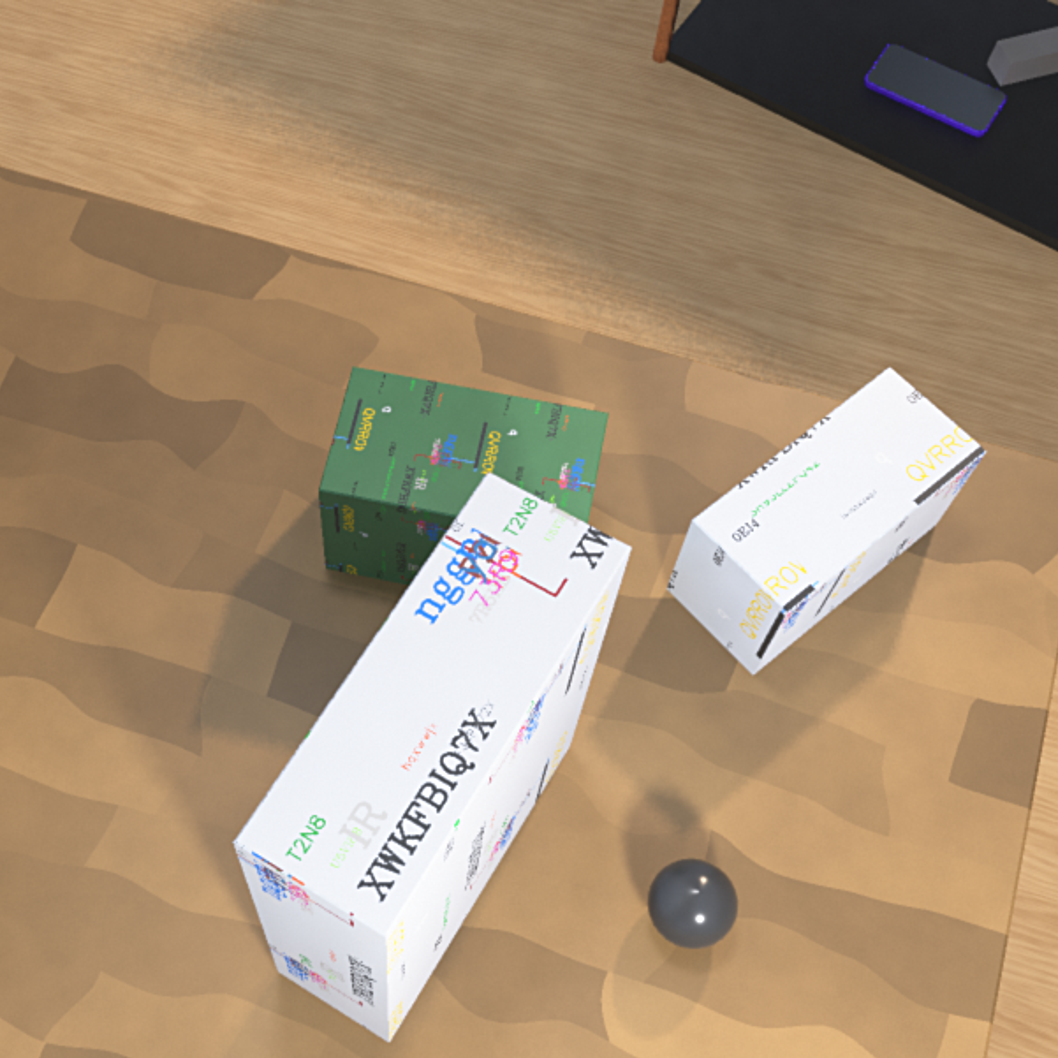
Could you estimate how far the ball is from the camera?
64.3 cm

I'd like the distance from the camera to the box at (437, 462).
68.7 cm

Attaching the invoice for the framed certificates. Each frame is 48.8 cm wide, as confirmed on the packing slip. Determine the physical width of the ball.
3.8 cm

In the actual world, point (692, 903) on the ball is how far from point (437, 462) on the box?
22.8 cm

